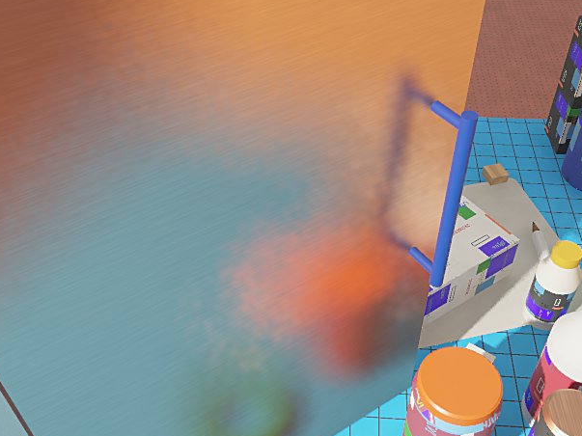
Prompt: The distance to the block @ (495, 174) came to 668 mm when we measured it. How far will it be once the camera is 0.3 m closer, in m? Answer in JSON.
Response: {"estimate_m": 0.368}

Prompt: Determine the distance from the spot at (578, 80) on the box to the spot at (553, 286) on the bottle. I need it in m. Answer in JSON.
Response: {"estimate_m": 0.248}

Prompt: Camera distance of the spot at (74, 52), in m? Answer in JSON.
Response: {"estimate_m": 0.195}

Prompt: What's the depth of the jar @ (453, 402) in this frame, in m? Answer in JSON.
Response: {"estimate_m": 0.383}

